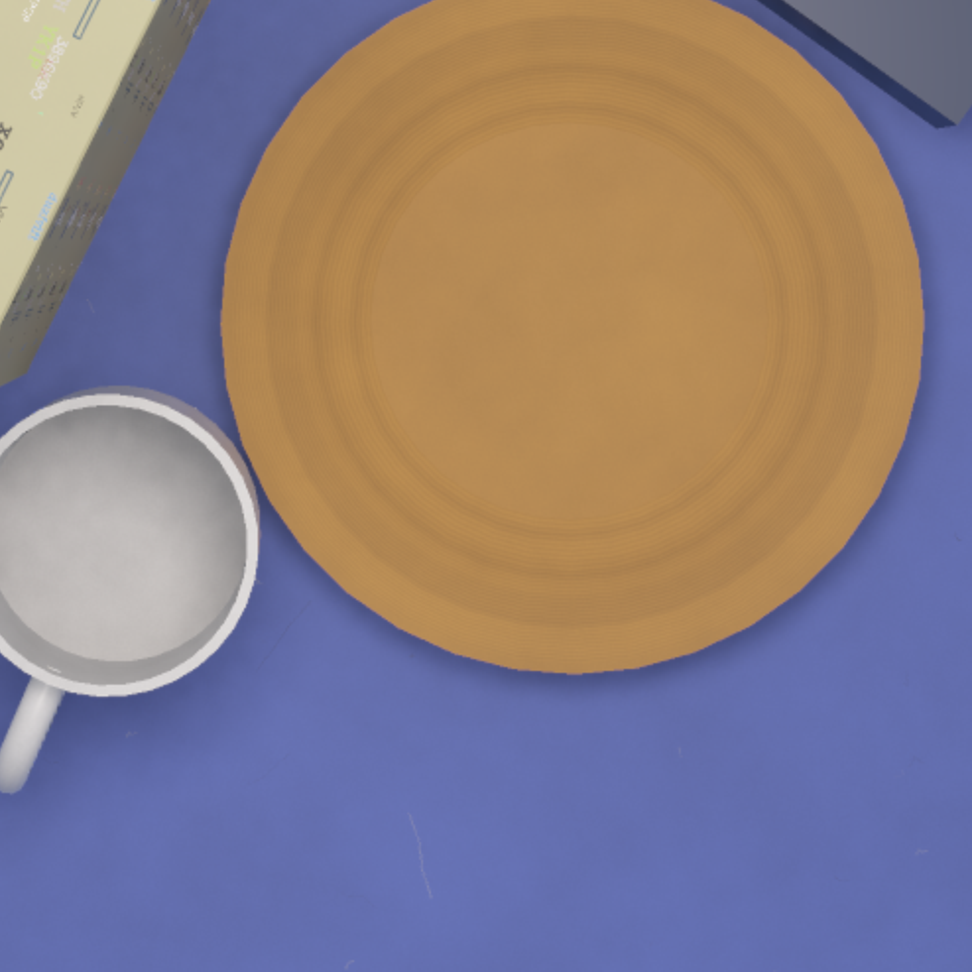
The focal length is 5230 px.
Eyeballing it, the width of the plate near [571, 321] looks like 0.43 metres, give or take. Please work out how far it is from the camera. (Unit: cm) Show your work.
Physical span ≈ 20.1 cm
Endpoints: (325, 74), (820, 569)
Span in pixels = √((820 - 325)² + (569 - 74)²) = 700 px
Depth = focal length · physical span / span in pixels = 5230 · 20.1 / 700 = 150.2 cm
